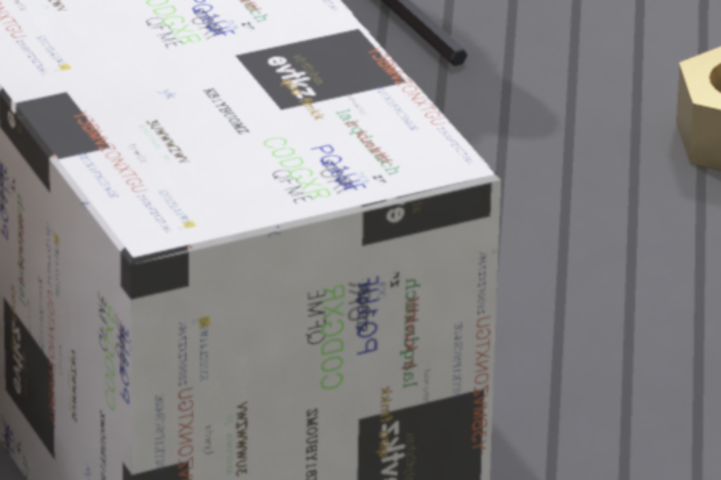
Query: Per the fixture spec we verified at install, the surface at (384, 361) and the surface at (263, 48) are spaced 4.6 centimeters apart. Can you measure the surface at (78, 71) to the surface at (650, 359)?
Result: 9.7 centimeters
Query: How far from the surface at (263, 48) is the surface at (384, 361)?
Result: 4.6 centimeters
